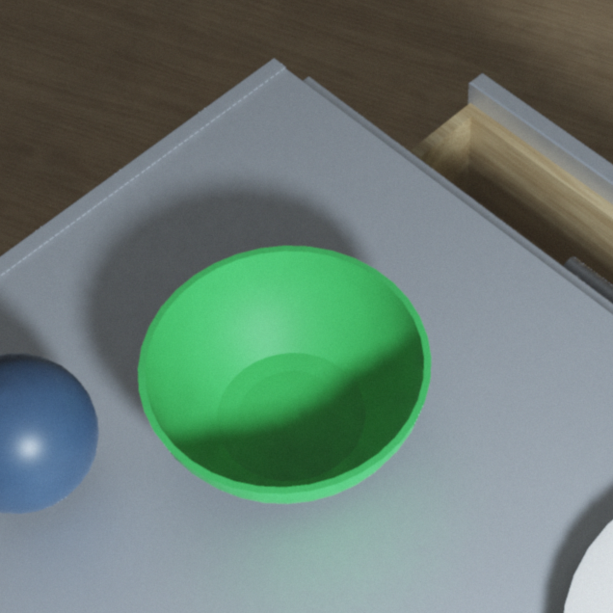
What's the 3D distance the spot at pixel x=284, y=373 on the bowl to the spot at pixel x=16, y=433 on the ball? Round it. 5 inches
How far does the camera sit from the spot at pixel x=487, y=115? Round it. 38 inches
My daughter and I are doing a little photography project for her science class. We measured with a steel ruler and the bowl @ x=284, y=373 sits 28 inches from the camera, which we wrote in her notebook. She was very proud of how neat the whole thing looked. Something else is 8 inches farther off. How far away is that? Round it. 36 inches
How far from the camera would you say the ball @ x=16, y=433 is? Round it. 25 inches
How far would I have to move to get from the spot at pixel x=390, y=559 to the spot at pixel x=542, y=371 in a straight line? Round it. 5 inches
